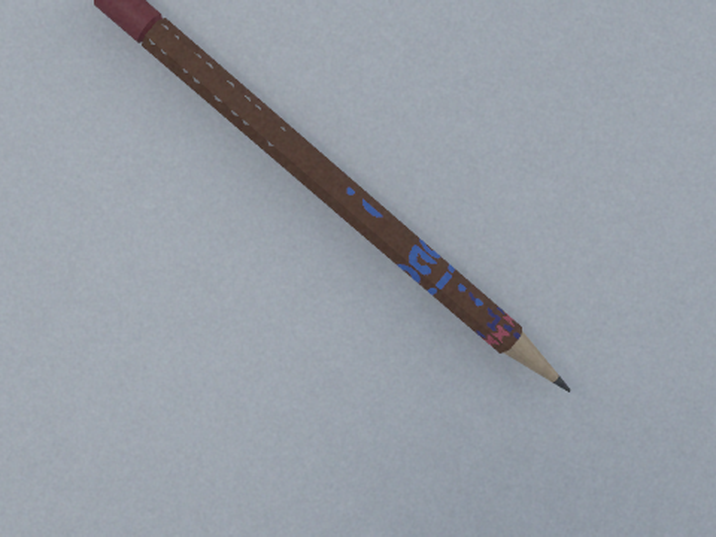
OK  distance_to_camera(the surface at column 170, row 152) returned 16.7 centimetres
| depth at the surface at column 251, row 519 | 17.3 centimetres. |
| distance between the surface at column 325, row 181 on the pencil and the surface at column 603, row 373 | 7.1 centimetres. |
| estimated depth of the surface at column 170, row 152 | 16.7 centimetres. |
